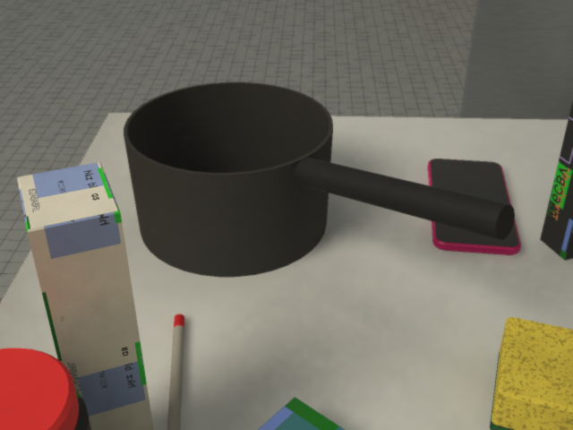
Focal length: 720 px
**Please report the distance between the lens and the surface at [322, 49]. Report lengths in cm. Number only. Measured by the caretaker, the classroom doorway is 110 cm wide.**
358

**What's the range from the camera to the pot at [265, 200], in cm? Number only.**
53.4

